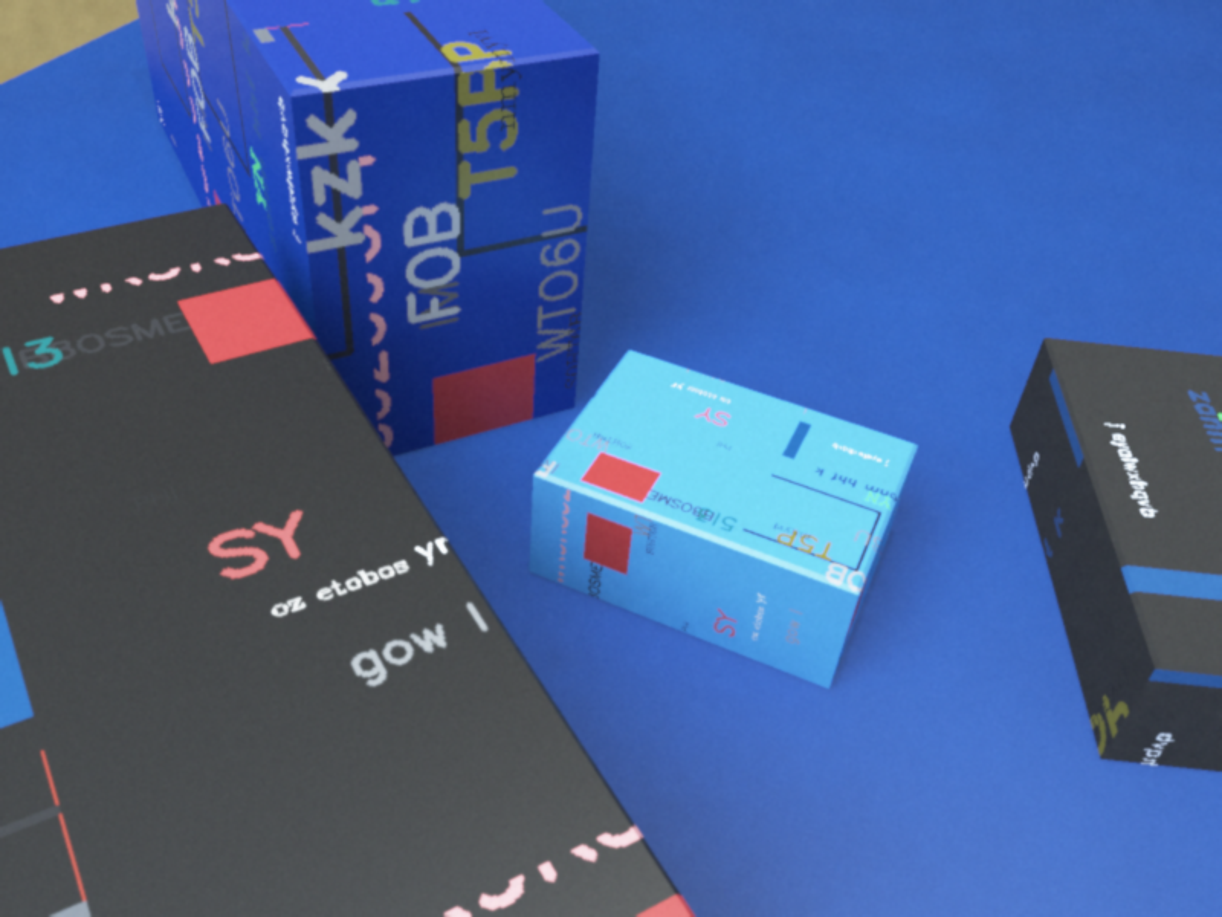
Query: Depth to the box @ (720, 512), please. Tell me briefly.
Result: Along the camera's viewing axis, the box @ (720, 512) is 223 millimeters out.
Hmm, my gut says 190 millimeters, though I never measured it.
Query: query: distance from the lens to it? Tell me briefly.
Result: The box @ (720, 512) has a depth from the camera of 223 millimeters.
